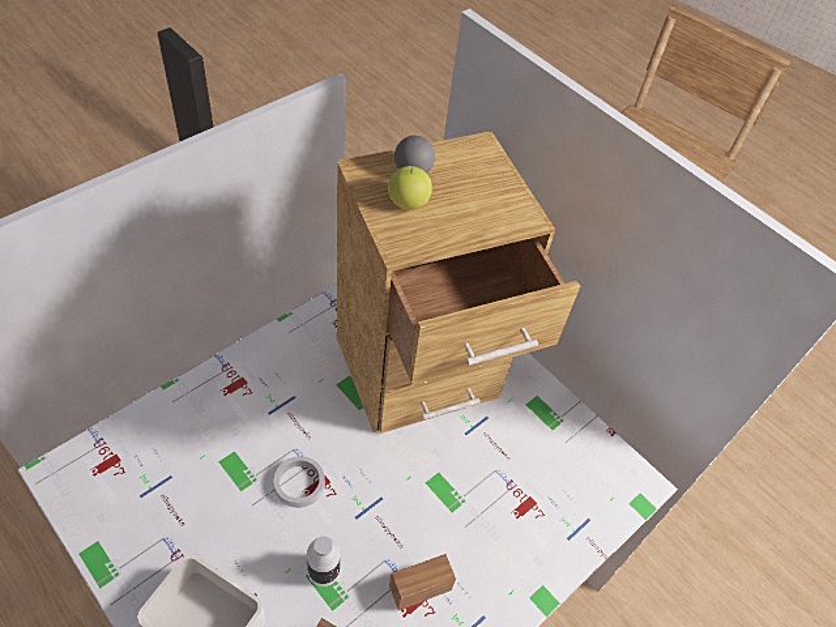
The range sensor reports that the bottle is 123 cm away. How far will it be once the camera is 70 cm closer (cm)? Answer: 53
